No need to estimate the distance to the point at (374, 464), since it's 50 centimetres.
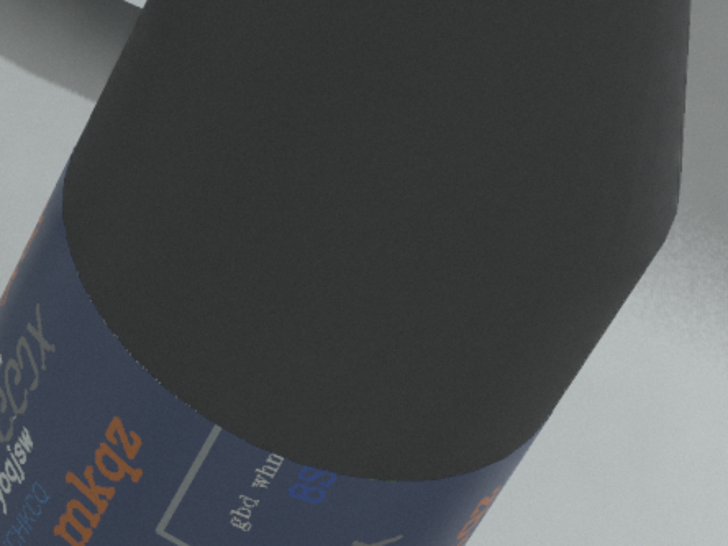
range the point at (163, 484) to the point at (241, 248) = 4.3 centimetres
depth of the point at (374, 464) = 50 centimetres
